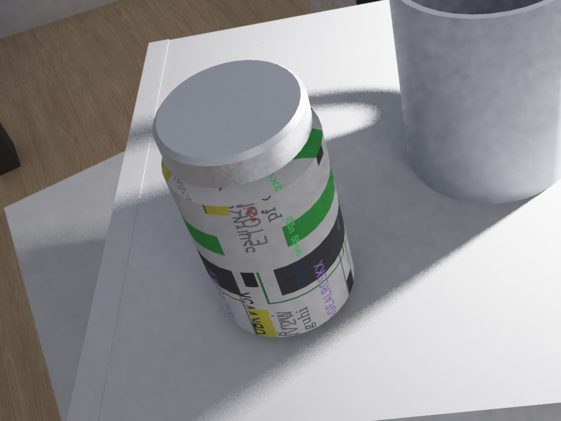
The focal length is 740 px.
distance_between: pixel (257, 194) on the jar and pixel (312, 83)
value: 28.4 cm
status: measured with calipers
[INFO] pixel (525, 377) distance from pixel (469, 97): 16.2 cm
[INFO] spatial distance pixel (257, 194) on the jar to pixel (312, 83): 28.4 cm
